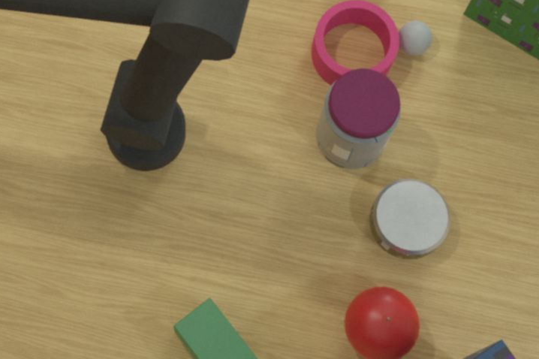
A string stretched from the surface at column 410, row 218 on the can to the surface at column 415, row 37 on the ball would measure 21 cm.
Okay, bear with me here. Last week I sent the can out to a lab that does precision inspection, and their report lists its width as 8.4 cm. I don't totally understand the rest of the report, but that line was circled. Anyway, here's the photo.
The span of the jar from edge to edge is 7.8 cm.
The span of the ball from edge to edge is 3.7 cm.
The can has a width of 8.4 cm.
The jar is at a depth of 118.9 cm.
